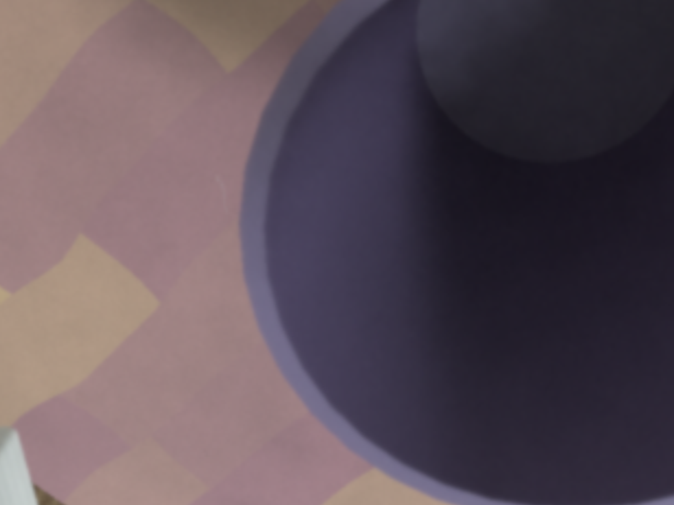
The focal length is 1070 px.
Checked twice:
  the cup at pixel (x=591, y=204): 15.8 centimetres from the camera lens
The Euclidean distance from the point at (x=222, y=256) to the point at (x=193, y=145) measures 2 centimetres.
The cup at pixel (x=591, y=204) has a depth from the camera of 15.8 centimetres.
